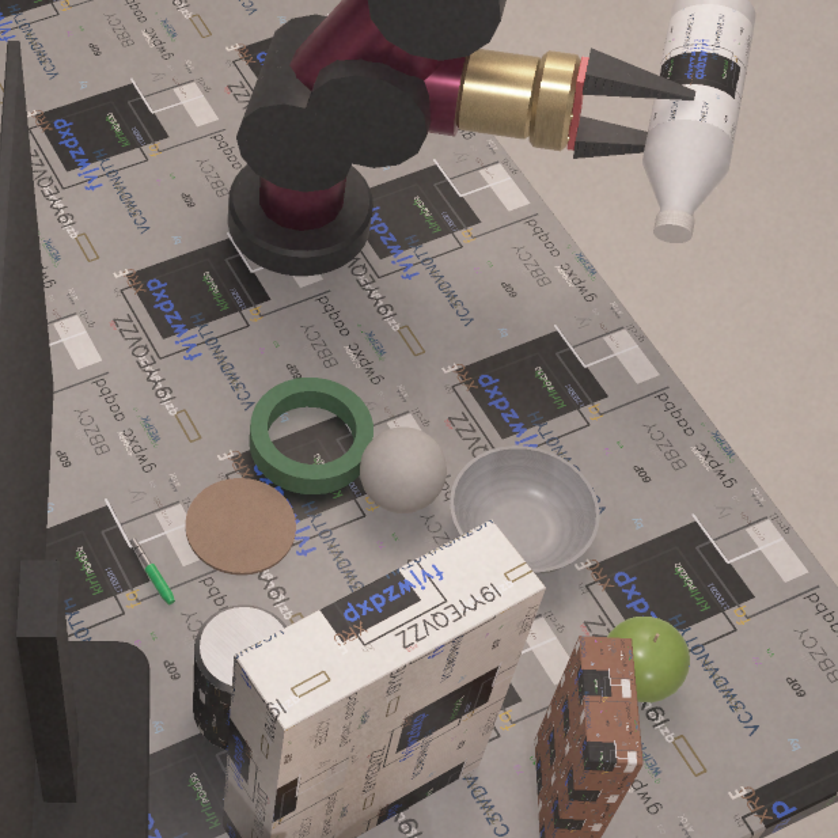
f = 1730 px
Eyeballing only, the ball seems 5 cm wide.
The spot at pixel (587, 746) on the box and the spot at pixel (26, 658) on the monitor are 38 cm apart.
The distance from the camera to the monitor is 110 cm.
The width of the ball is 7 cm.
